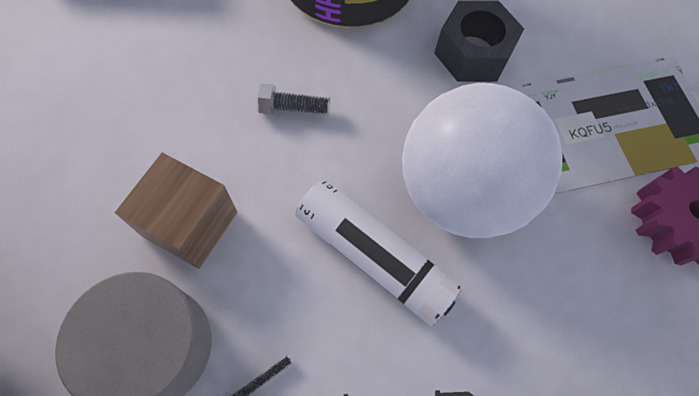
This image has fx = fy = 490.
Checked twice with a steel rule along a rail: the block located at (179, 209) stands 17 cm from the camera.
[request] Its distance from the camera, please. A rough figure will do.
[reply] 17 cm.
